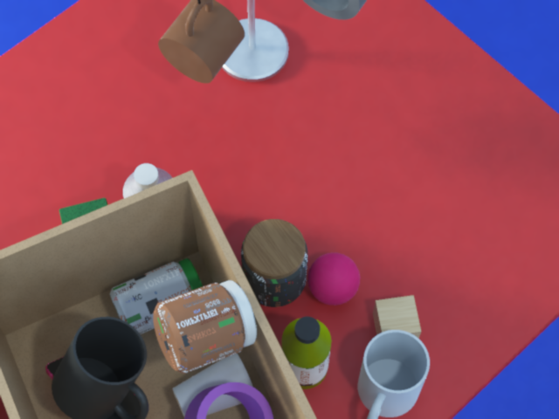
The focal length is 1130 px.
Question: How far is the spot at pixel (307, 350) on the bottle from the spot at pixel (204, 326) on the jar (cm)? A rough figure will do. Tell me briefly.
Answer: Just about 16 cm.

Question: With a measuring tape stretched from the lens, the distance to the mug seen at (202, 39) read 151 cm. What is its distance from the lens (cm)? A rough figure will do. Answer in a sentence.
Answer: The camera is 151 cm from the mug seen at (202, 39).

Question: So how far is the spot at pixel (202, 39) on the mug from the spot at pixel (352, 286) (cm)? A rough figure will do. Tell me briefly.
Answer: 39 cm

